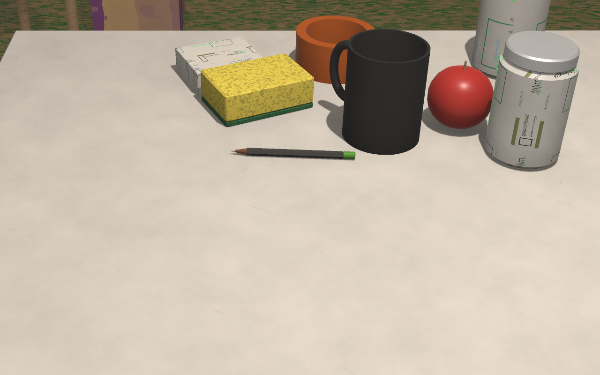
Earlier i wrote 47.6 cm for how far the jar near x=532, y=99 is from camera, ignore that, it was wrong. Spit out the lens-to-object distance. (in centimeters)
About 84 cm.
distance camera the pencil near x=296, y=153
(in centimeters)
About 89.1 cm.
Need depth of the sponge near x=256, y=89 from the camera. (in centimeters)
About 93.7 cm.
